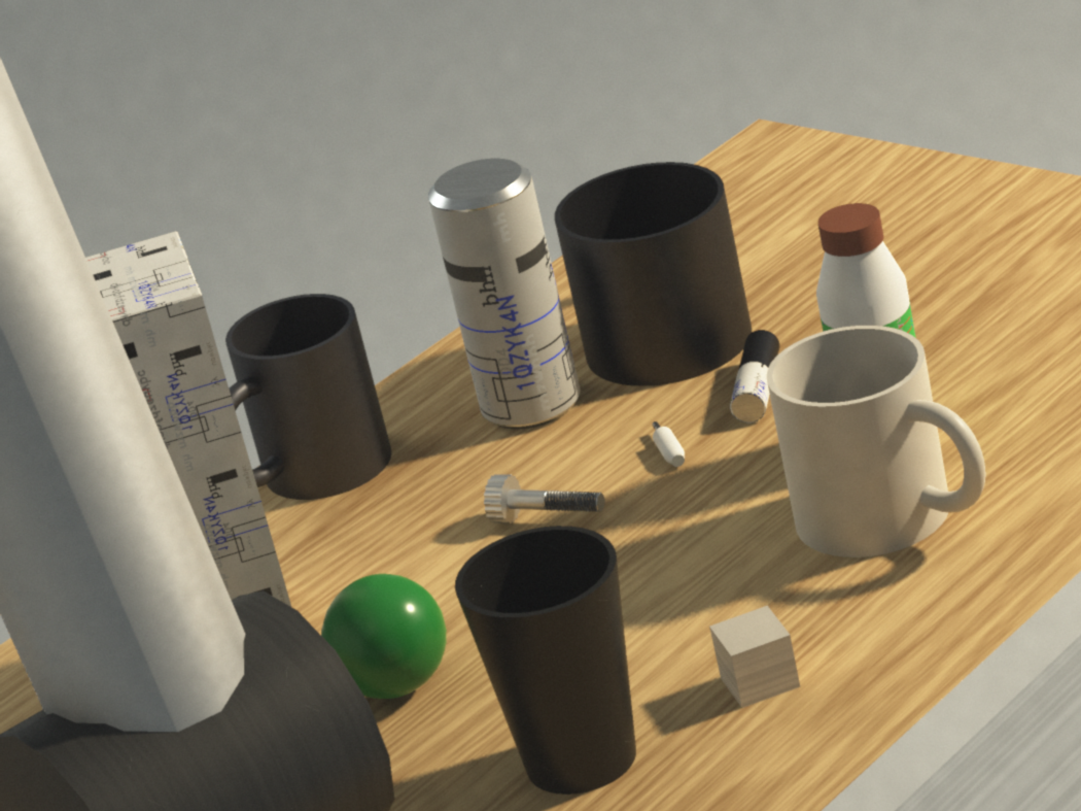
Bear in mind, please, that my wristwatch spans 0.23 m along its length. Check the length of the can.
0.14 m

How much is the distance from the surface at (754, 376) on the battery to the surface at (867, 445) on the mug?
0.17 m

